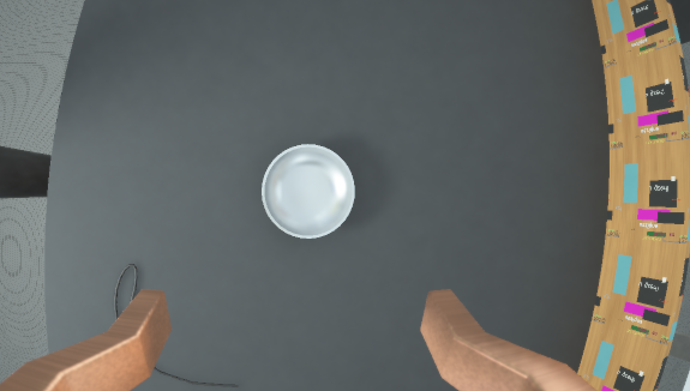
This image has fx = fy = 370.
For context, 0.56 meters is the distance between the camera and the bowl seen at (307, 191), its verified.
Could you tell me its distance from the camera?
0.56 meters.
